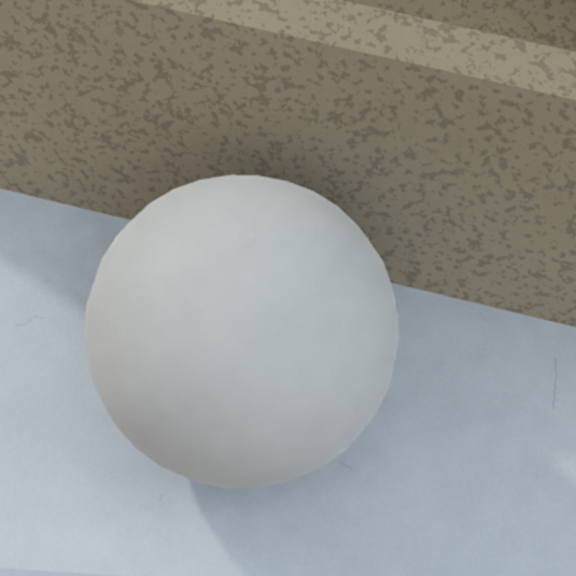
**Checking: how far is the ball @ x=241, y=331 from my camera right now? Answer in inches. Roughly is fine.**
12 inches.

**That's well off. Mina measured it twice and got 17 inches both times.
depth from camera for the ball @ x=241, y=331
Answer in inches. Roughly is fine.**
17 inches.

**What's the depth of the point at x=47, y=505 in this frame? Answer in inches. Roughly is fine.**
19 inches.

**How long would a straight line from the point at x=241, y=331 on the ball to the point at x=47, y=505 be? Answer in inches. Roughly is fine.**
4 inches.

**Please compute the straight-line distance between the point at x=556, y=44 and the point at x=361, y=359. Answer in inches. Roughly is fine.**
8 inches.

